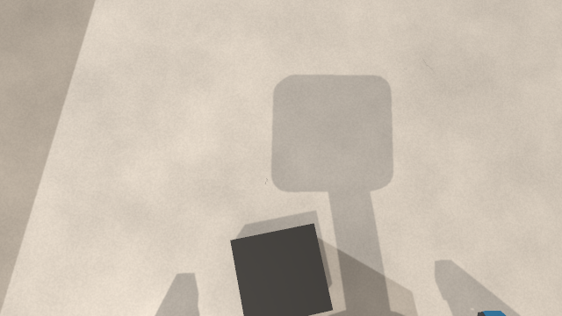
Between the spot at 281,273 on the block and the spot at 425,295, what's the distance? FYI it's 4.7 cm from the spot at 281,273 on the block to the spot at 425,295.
From what you told me, 4.7 cm.
